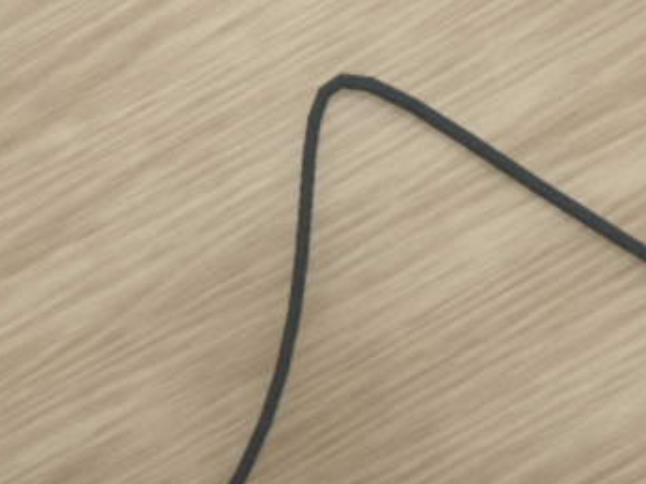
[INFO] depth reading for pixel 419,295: 12.4 cm.
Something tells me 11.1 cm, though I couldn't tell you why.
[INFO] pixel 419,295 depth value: 12.4 cm.
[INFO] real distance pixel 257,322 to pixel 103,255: 4.1 cm.
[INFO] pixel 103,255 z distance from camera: 12.3 cm.
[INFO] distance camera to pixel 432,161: 12.8 cm.
